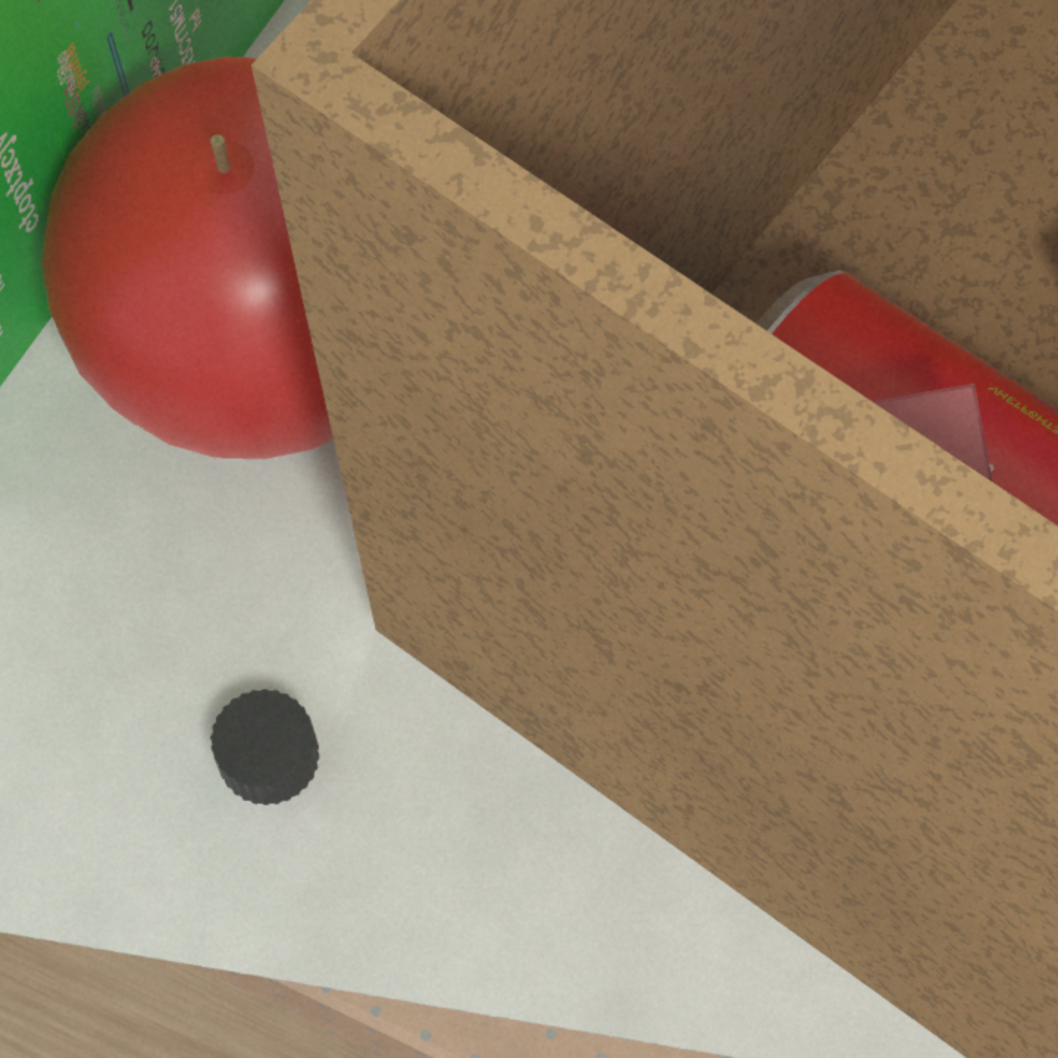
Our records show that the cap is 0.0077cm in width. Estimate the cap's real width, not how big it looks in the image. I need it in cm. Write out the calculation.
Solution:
0.0077cm can't be right, so I'll go by the picture.
Depth: about 61.0 cm
Edges: (217, 763), (313, 731)
Apparent size = sqrt((313 - 217)^2 + (763 - 731)^2) = 101 px
Focal length: about 3100 px
Real size = depth * apparent size / focal length = 61.0 * 101 / 3100 = 2.0 cm
